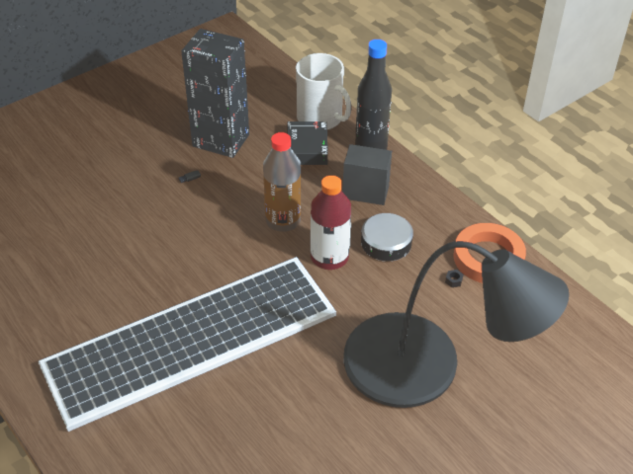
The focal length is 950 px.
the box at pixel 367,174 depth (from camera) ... 1.61 meters
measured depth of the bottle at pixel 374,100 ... 1.64 meters
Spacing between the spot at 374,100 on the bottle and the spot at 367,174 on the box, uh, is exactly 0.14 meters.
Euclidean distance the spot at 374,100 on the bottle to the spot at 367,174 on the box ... 0.14 meters
